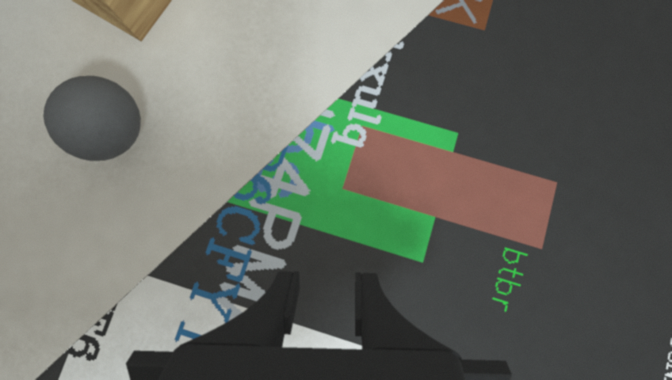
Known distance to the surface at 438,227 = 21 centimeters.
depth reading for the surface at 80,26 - 23.1 centimeters
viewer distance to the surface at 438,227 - 21 centimeters
